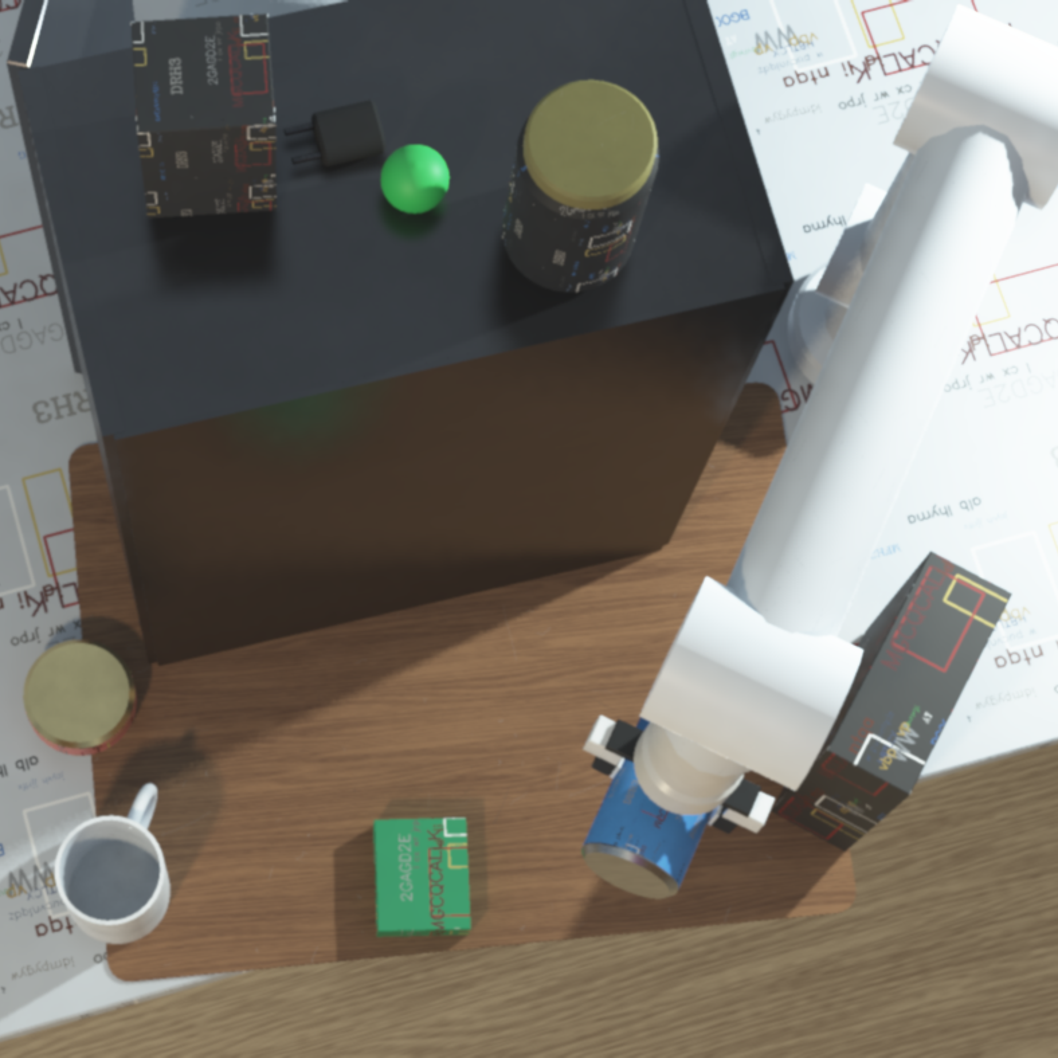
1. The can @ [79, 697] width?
Approximately 0.08 metres.
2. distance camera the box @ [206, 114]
Its depth is about 1.52 metres.
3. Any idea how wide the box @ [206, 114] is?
It's about 0.08 metres across.
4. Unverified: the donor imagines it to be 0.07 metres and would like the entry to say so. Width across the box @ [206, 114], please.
Looks like 0.08 metres.
